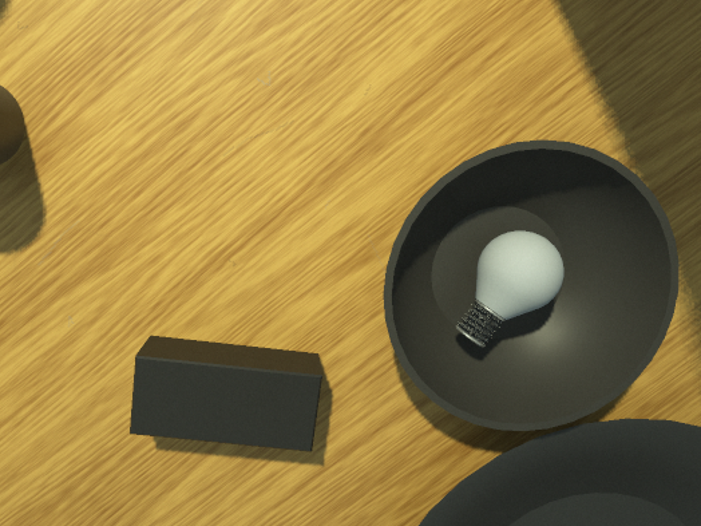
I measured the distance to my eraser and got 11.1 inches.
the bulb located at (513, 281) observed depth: 8.2 inches
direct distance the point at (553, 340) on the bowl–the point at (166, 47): 7.7 inches
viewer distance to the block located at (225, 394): 8.4 inches
